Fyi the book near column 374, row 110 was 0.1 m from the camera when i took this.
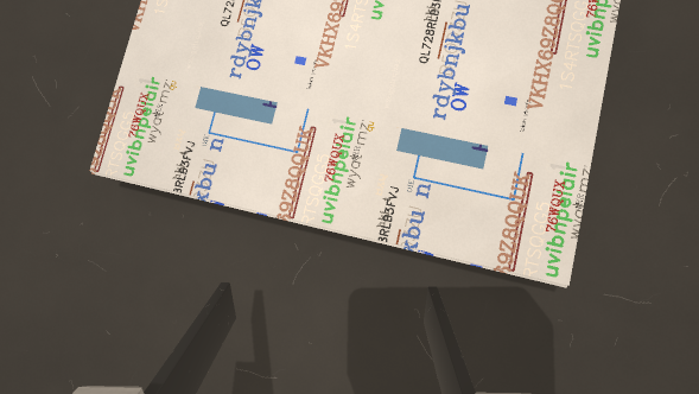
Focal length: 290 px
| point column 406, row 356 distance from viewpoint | 0.104 m |
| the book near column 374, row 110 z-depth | 0.1 m |
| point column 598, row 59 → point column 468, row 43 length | 0.043 m |
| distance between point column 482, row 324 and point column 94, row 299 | 0.15 m |
